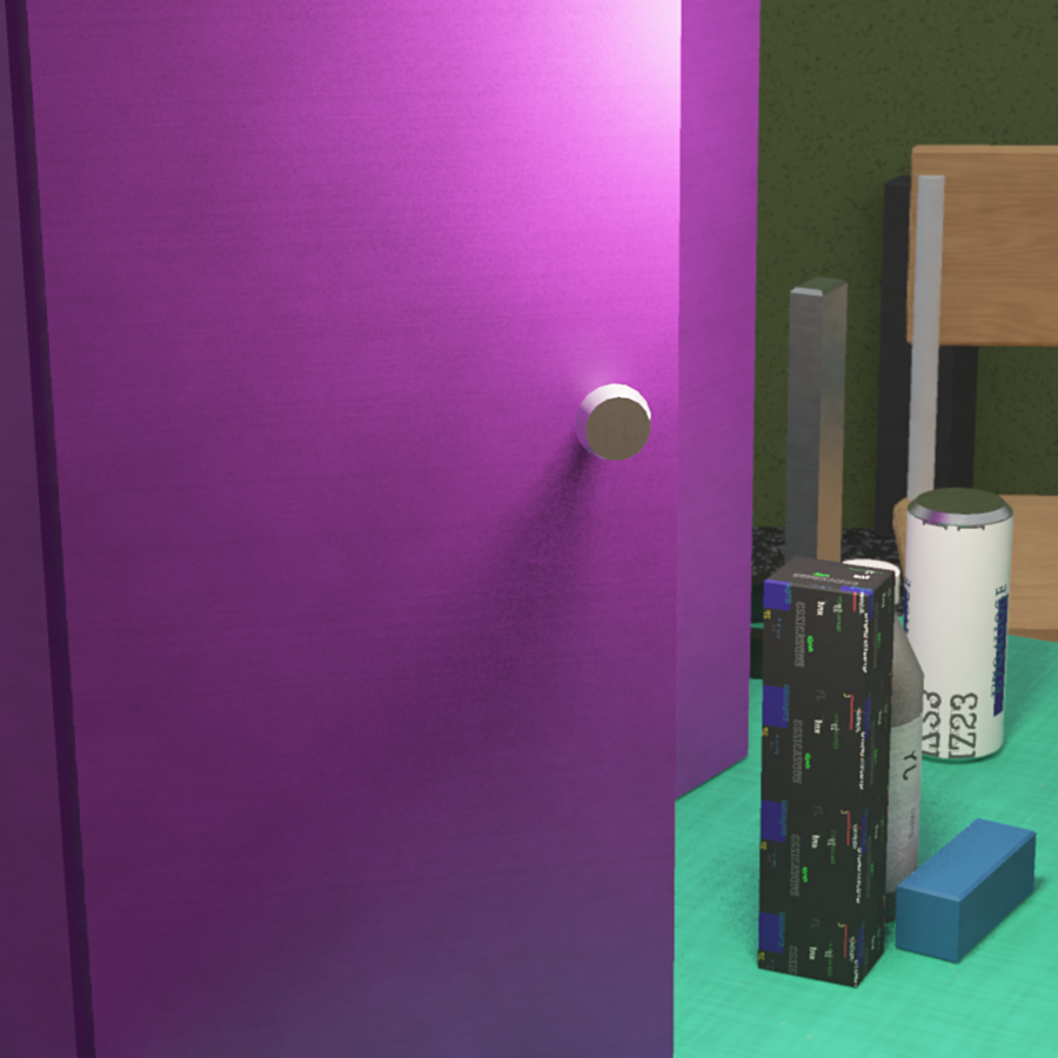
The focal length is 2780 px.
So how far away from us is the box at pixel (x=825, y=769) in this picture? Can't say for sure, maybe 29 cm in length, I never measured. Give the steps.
Real span ≈ 18.3 cm
Endpoints: (817, 979), (830, 561)
Span in the image = √((830 - 817)² + (979 - 561)²) = 418 px
Distance from the camera = focal length · real span / span in the image = 2780 · 18.3 / 418 = 121.7 cm
